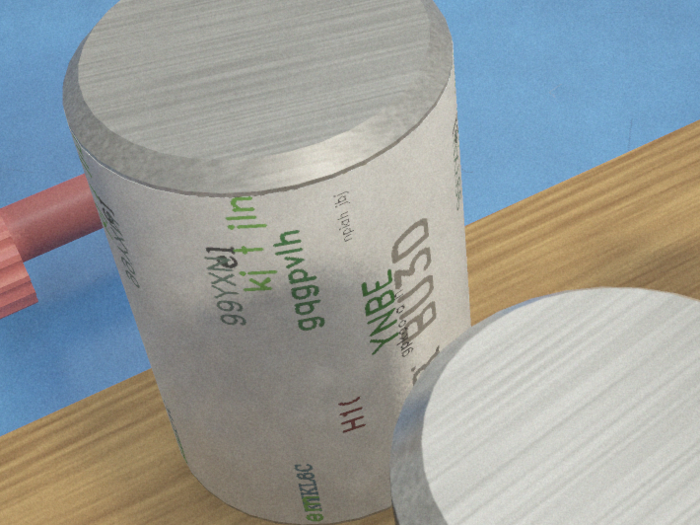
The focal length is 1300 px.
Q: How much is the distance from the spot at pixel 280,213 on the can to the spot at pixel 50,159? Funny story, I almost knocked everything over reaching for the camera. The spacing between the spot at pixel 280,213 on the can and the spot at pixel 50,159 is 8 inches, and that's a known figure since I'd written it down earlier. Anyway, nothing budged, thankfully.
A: 8 inches
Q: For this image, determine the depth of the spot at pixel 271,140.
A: ~9 inches
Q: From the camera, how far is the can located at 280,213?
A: ~9 inches
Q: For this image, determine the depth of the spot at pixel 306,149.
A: ~9 inches
